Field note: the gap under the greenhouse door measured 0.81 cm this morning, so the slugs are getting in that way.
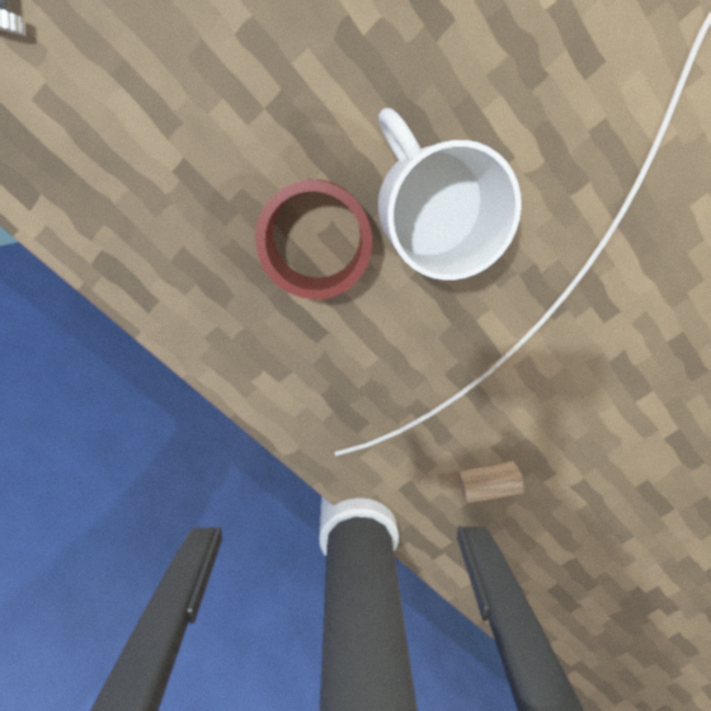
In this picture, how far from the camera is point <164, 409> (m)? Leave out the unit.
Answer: 0.743
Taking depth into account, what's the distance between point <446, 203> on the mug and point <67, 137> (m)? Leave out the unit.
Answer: 0.313
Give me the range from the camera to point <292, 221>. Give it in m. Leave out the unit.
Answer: 0.387
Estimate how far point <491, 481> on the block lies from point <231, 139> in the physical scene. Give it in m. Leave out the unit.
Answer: 0.41
